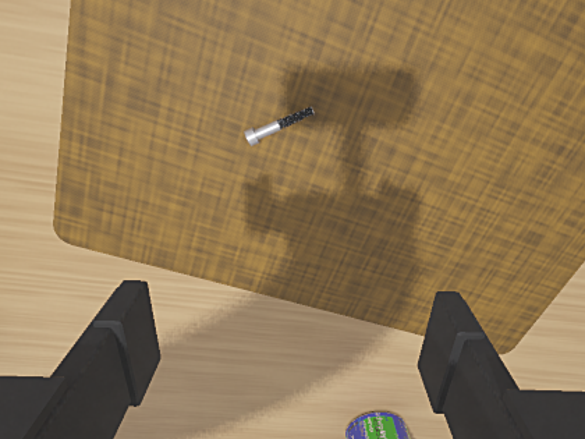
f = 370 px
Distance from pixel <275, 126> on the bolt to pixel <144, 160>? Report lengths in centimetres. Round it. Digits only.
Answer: 11
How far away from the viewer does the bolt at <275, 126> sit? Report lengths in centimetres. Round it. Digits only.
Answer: 27
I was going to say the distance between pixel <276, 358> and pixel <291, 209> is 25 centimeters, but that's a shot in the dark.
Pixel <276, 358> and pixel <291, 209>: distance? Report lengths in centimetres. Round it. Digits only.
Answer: 17
